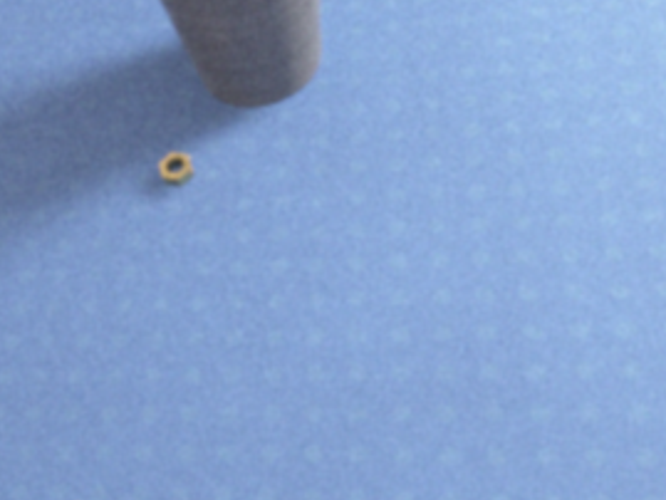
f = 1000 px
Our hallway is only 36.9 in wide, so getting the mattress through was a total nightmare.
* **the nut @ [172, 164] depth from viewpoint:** 16.7 in.
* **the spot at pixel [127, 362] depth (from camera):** 15 in.
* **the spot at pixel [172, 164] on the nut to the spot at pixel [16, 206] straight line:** 2.9 in.
